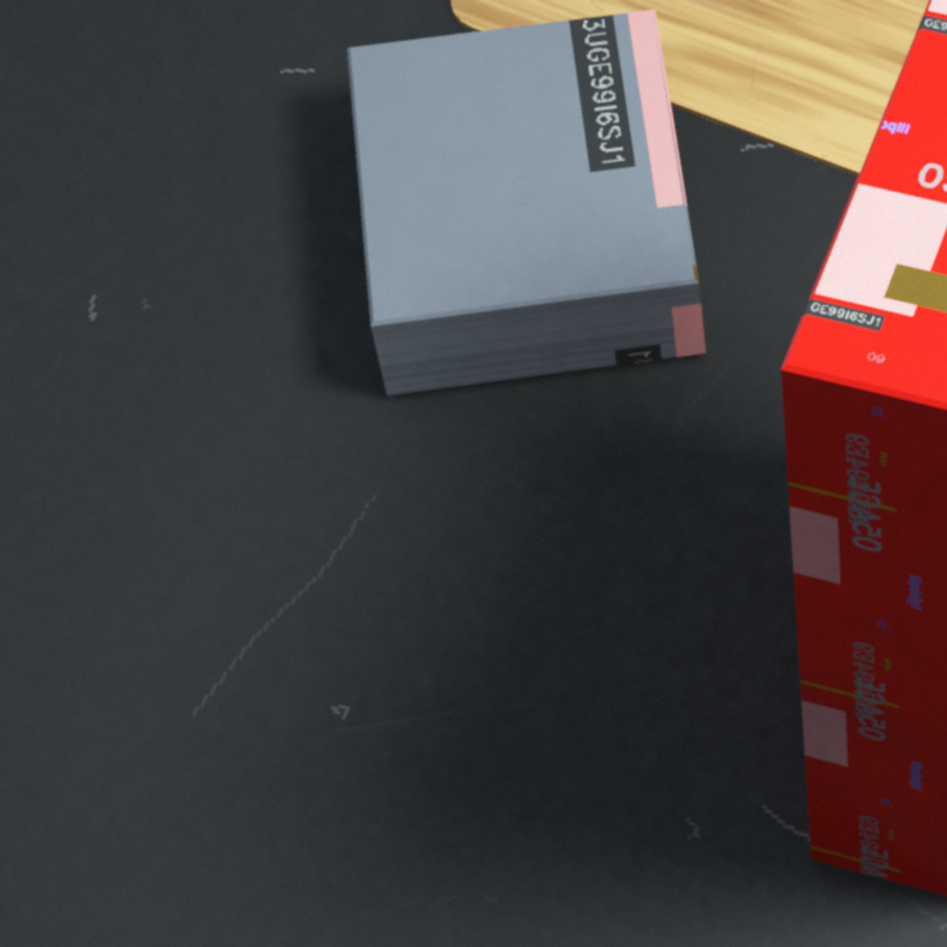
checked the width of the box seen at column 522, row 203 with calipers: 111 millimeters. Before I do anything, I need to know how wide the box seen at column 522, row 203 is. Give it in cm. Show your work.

Actual size ≈ 11.1 cm (given)
So the width is 11.1 cm.
